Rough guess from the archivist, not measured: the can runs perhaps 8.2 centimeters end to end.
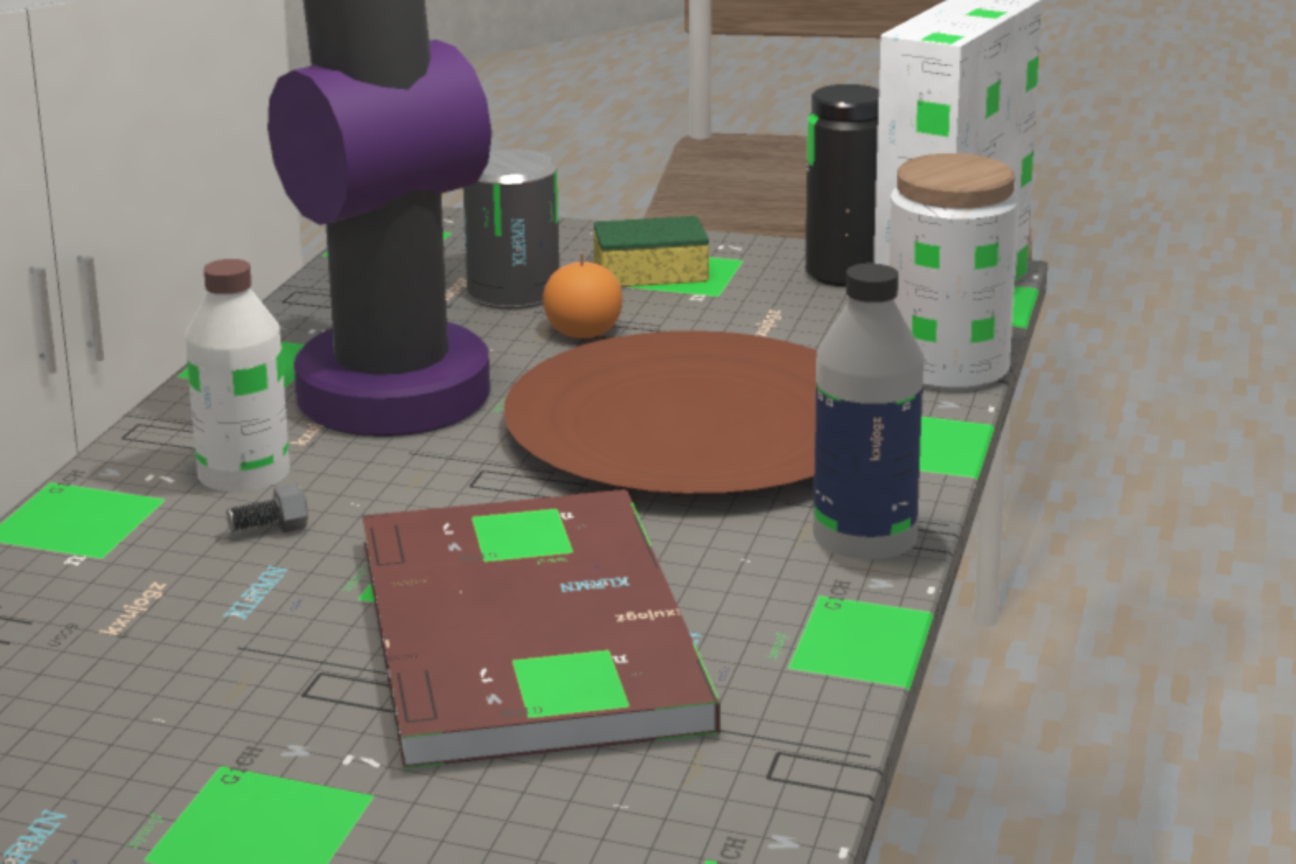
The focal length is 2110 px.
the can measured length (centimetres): 12.3
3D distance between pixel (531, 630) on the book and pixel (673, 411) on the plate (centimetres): 32.6
